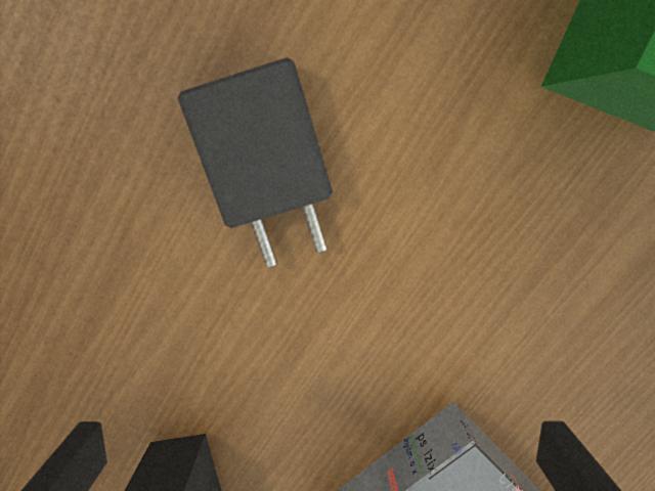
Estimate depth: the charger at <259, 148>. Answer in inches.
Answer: The camera is separated from the charger at <259, 148> by 5 inches.
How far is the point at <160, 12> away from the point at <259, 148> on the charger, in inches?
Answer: The vector from the point at <259, 148> on the charger to the point at <160, 12> has a length of 2 inches.
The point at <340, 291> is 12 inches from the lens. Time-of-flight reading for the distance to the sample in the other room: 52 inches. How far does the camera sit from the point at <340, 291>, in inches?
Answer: The camera sees the point at <340, 291> at a depth of 12 inches.
